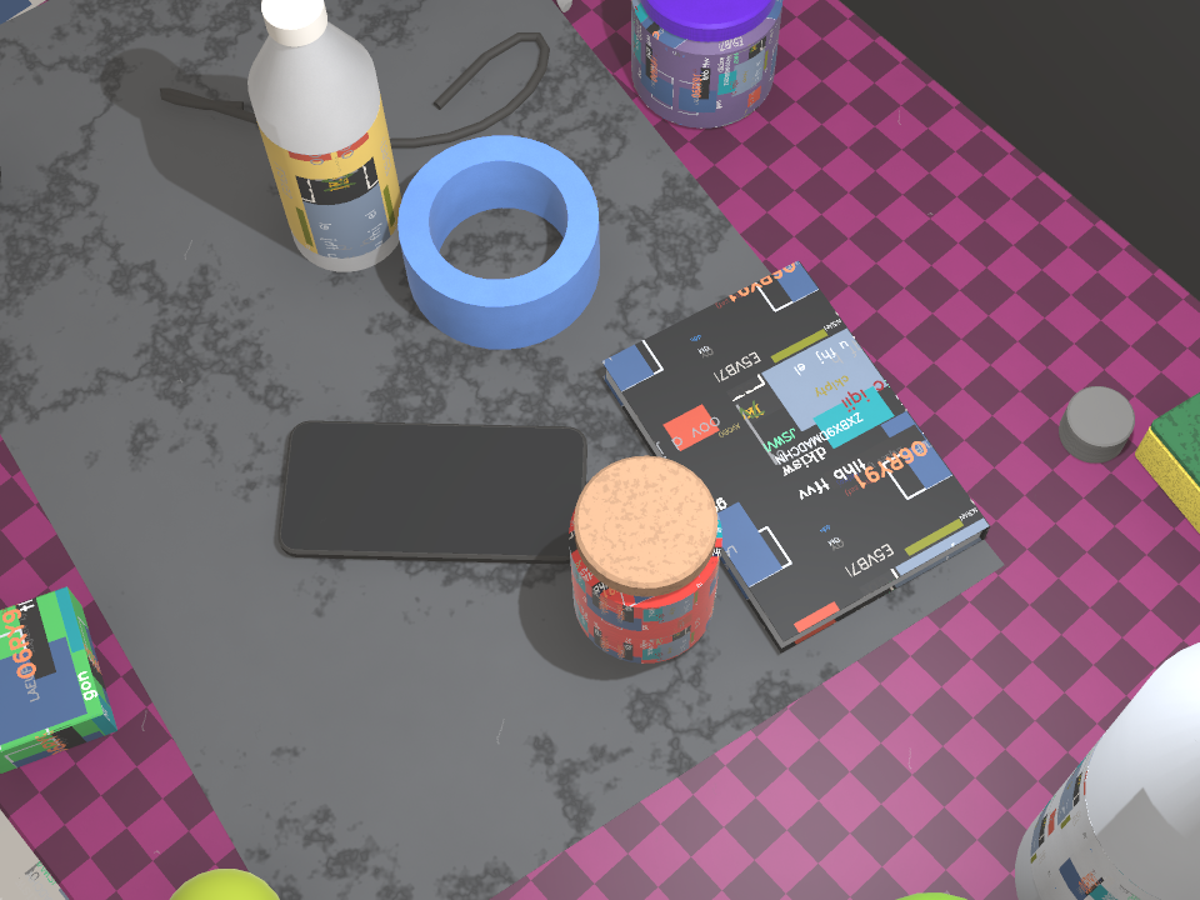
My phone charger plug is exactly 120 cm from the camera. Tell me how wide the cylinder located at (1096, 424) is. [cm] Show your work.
Depth ≈ 98.1 cm
Opposite edges: (1066, 409), (1126, 439)
Apparent size = √((1126 − 1066)² + (439 − 409)²) = 67 px
Focal length ≈ 1860 px
Actual size = depth × apparent size ÷ focal length = 98.1 × 67 ÷ 1860 = 3.5 cm
